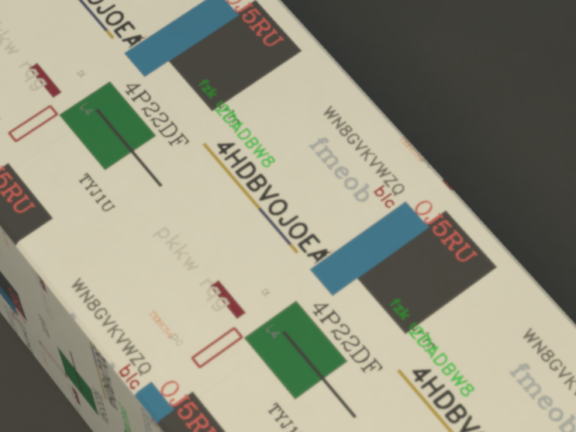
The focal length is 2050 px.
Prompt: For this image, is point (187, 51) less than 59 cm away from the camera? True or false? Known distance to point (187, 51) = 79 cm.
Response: false

